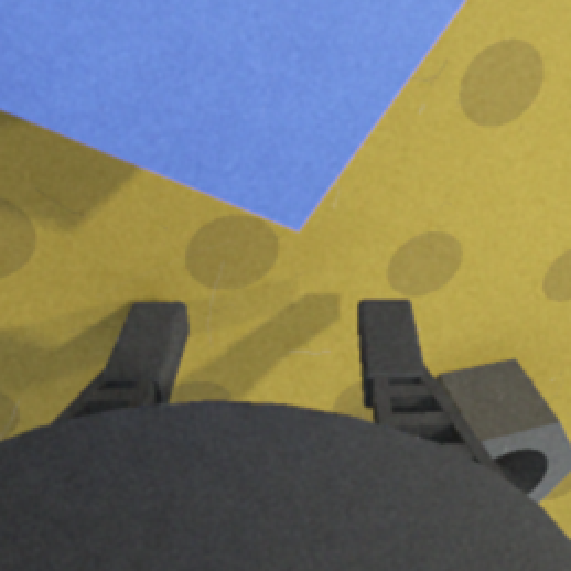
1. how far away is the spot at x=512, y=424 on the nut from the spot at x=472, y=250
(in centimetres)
~4.4 centimeters
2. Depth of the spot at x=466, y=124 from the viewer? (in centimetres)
~11 centimeters
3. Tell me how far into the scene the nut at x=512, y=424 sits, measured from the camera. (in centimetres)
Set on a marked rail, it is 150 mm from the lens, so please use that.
15 centimeters
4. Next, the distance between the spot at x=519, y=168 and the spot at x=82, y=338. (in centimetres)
~9.7 centimeters
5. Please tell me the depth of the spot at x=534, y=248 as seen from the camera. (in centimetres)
~14 centimeters
